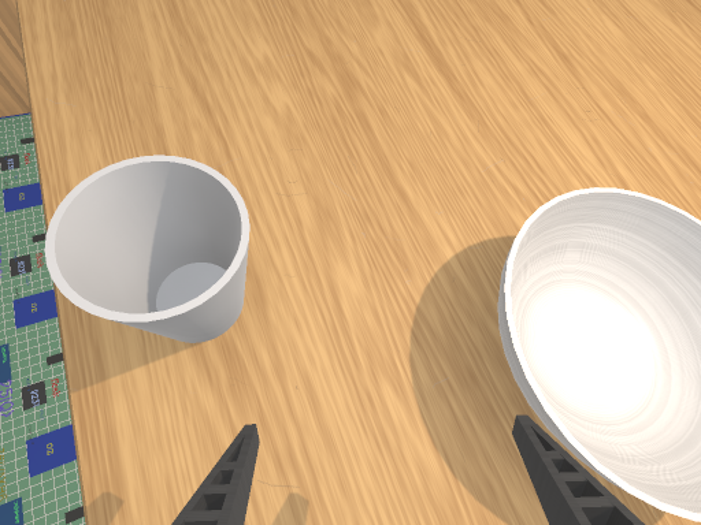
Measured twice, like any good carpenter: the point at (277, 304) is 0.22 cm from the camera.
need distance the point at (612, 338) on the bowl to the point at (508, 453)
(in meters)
Approx. 0.103 m.
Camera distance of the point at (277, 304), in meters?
It looks closer to 0.22 m, so I'd double-check that 0.22 cm.
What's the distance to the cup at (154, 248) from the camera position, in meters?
Approx. 0.192 m.
